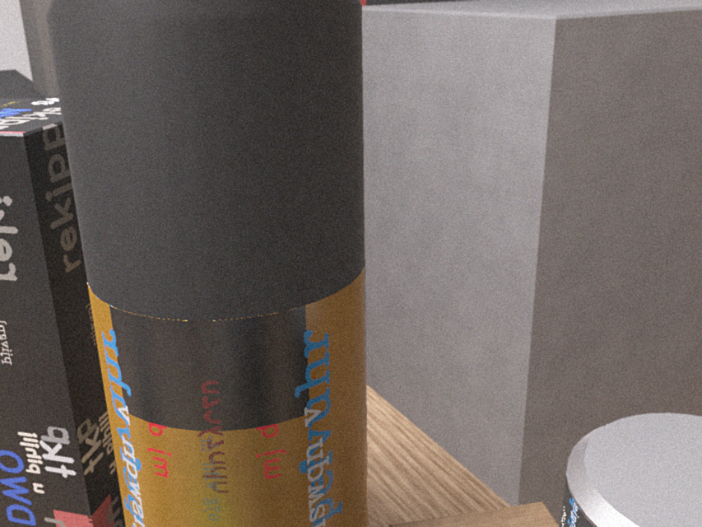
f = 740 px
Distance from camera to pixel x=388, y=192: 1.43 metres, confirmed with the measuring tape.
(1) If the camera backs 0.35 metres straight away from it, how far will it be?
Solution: 1.78 metres
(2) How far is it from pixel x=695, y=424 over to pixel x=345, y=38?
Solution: 0.166 metres
